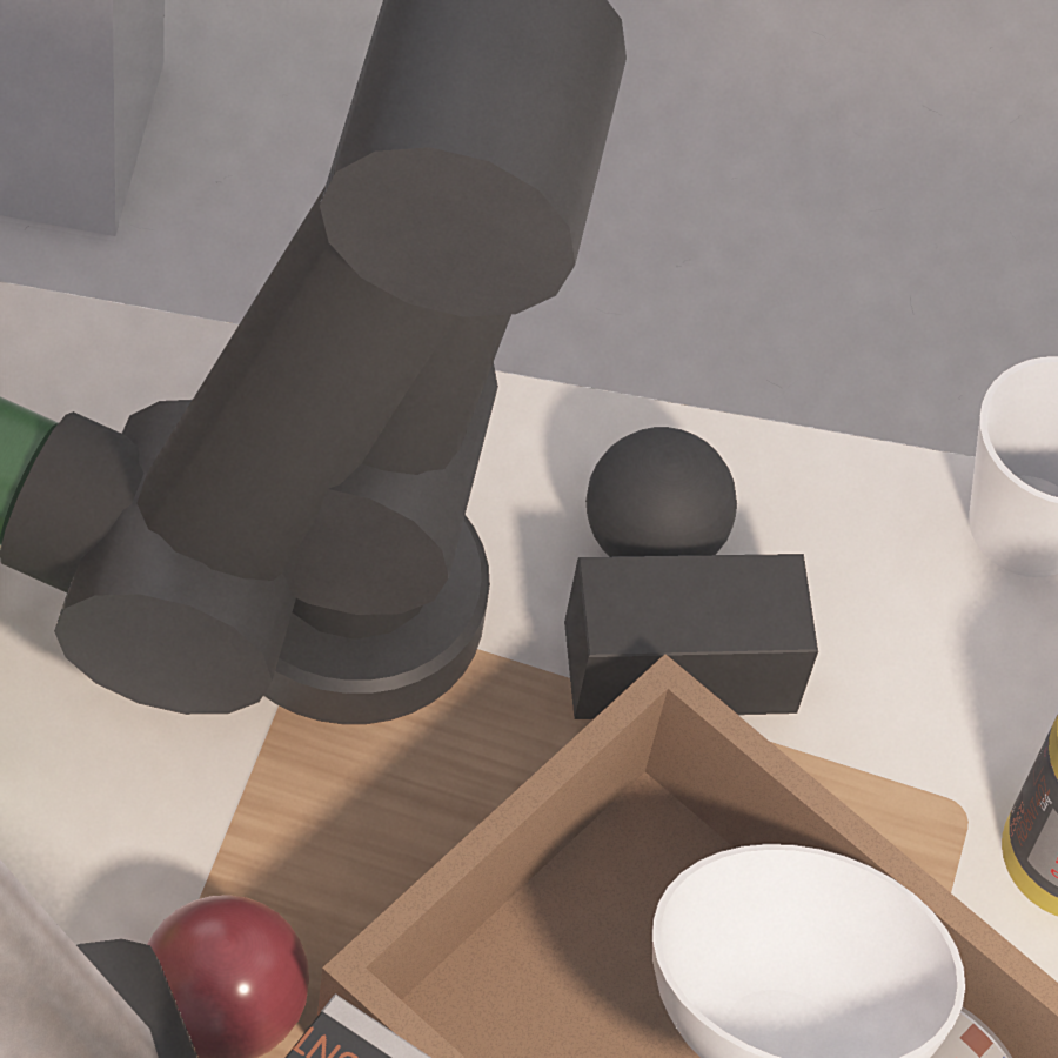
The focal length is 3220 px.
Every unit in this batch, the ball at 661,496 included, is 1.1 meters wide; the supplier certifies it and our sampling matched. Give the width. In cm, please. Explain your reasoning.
1.1 meters can't be right, so I'll go by the picture.
Distance: about 140.4 cm
Opposite edges: (587, 492), (735, 490)
Apparent size = sqrt((735 - 587)^2 + (492 - 490)^2) = 148 px
Physical size = distance * apparent size / focal length = 140.4 * 148 / 3220 = 6.5 cm
